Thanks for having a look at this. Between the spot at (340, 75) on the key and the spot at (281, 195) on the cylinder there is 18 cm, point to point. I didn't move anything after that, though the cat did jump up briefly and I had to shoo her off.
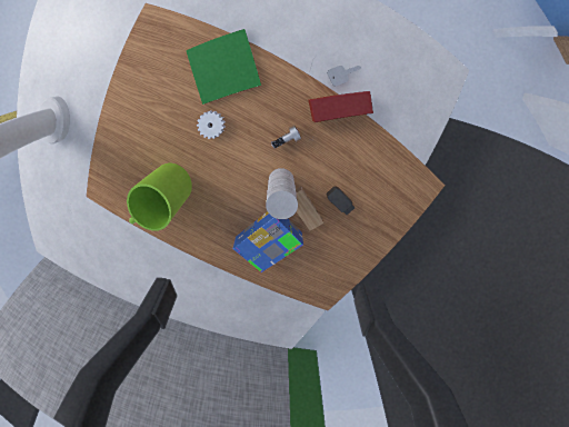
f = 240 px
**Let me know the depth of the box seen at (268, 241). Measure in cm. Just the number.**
35.5

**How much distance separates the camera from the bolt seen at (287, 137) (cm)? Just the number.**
29.8

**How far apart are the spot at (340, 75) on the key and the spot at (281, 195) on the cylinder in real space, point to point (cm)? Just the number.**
18

